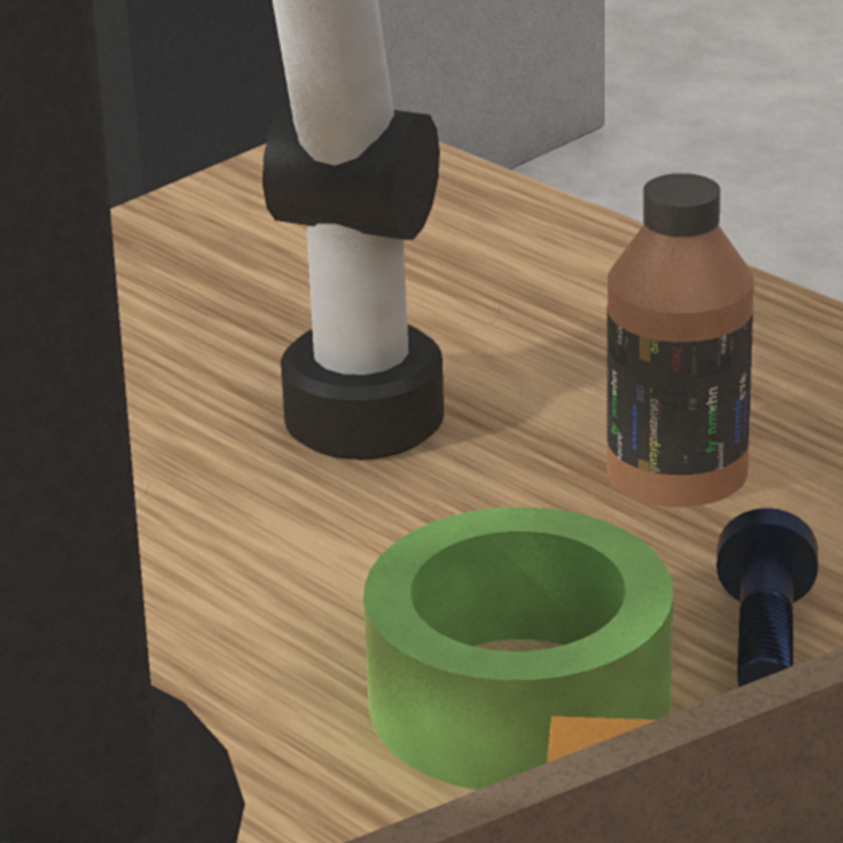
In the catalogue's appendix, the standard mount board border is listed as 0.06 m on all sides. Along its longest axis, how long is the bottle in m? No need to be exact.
0.13 m.

